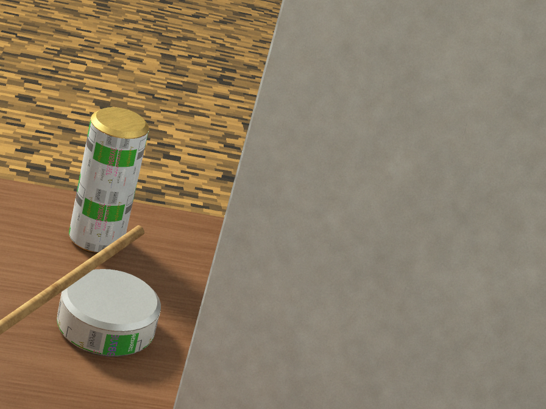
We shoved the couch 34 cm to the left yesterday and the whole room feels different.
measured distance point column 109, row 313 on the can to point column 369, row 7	39 cm
